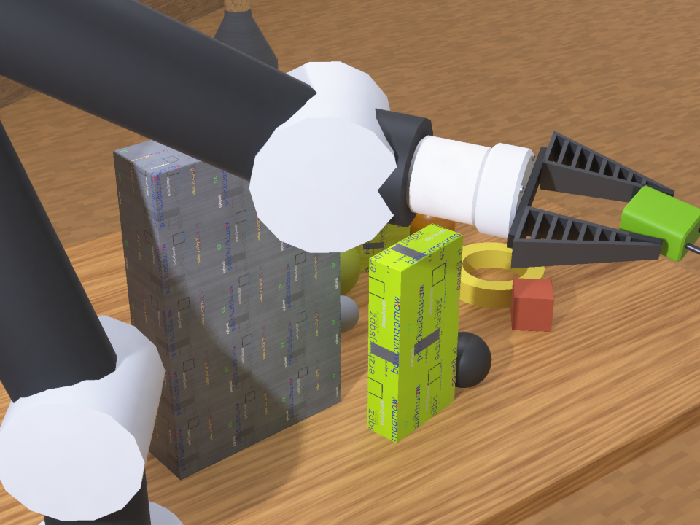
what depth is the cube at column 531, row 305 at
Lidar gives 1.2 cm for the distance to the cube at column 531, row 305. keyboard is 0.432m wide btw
I think there's been a mix-up: it looks like 1.246m, not 1.2 cm.
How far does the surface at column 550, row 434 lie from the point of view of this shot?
roughly 1.102m
